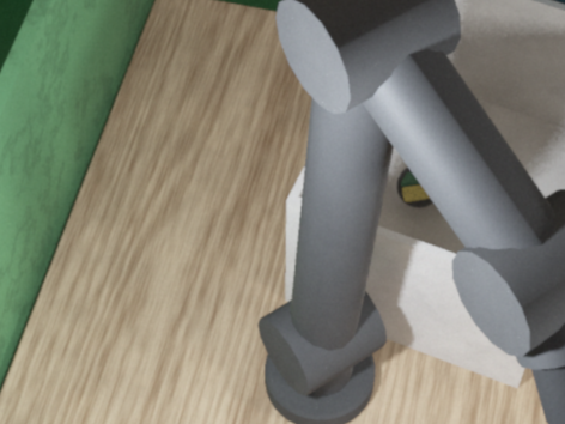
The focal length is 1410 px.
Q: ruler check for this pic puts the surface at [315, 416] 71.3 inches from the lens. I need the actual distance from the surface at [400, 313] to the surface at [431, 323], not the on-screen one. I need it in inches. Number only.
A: 1.7
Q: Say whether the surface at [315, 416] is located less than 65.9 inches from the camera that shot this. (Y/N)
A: N
